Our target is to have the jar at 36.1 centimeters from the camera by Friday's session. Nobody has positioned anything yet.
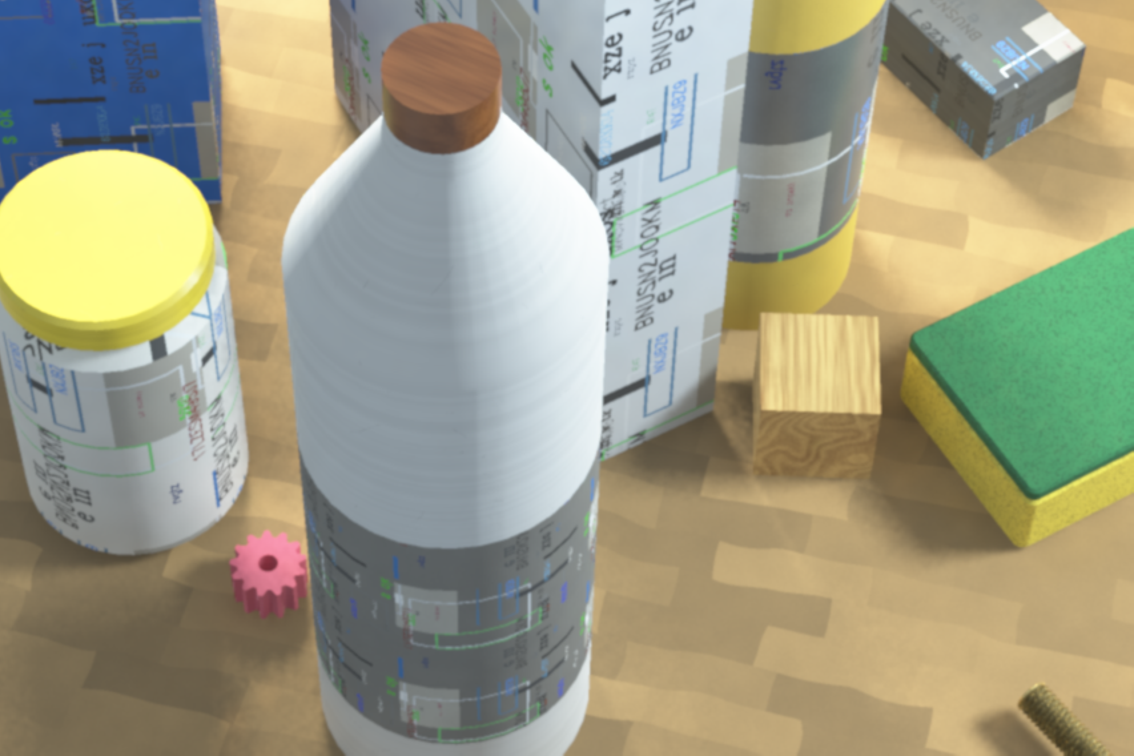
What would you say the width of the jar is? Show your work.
Depth ≈ 101.9 cm
Opposite edges: (2, 366), (235, 339)
Size in pixels = √((235 - 2)² + (366 - 339)²) = 235 px
Focal length ≈ 3220 px
Physical size = depth × size in pixels / focal length = 101.9 × 235 / 3220 = 7.4 cm
